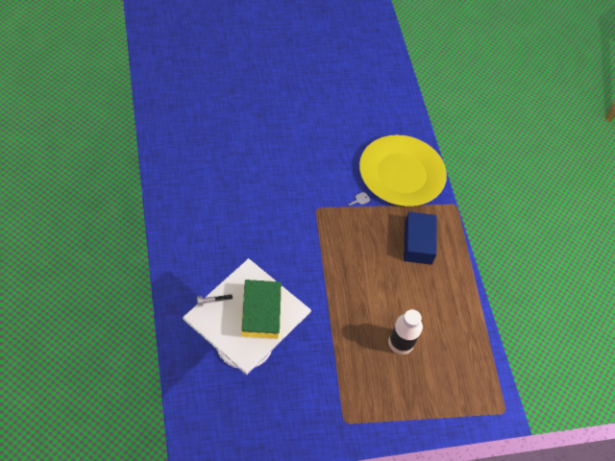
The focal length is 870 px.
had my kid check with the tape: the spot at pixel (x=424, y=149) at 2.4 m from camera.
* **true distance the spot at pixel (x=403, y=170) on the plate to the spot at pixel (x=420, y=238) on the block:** 0.25 m
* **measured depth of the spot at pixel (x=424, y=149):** 2.4 m
